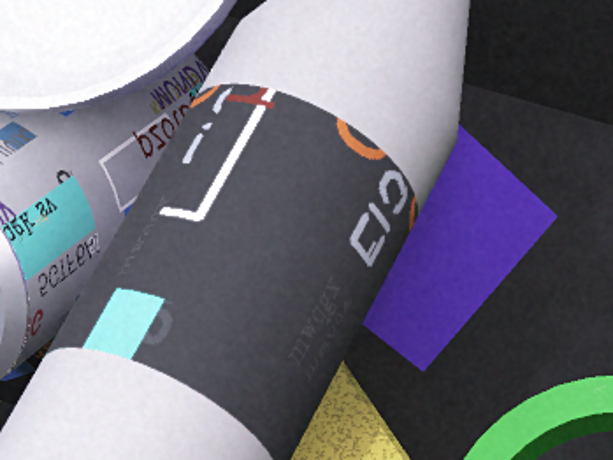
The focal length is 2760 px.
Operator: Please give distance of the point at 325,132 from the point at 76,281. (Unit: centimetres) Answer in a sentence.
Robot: It comes to 10.7 centimeters.
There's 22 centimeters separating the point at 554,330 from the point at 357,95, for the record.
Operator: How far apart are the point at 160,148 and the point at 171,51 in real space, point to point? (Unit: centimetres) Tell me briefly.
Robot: 6 centimeters
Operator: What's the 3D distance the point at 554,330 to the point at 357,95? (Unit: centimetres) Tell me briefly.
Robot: Based on your figure, 22 centimeters.
